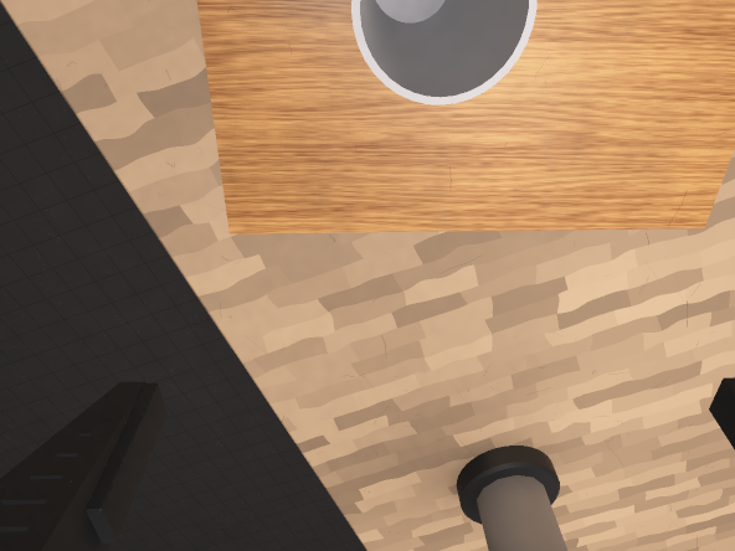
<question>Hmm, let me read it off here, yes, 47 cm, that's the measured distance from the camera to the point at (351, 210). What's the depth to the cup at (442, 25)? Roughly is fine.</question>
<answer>37 cm</answer>
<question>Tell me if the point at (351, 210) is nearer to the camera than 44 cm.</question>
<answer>No</answer>
